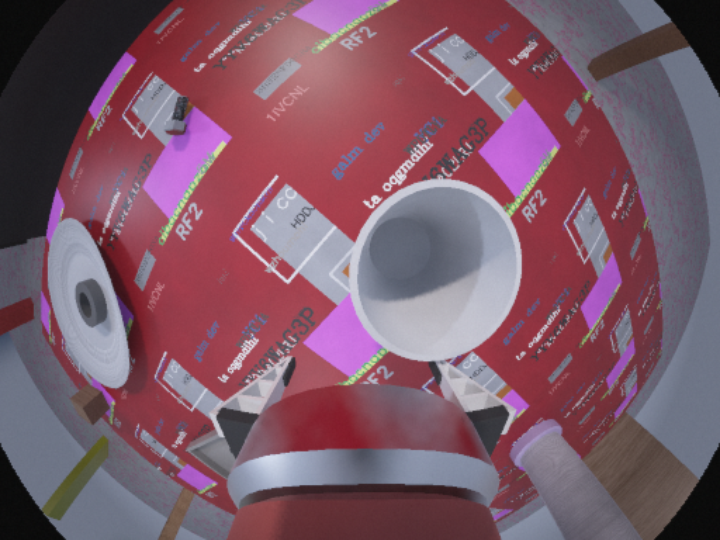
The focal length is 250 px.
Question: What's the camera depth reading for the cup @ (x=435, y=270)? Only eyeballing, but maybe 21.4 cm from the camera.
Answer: 16.8 cm.

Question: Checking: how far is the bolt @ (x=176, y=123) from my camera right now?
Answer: 14 cm.

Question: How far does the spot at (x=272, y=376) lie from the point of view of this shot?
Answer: 10 cm.

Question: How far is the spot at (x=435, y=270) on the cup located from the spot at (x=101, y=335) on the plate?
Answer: 39.6 cm.

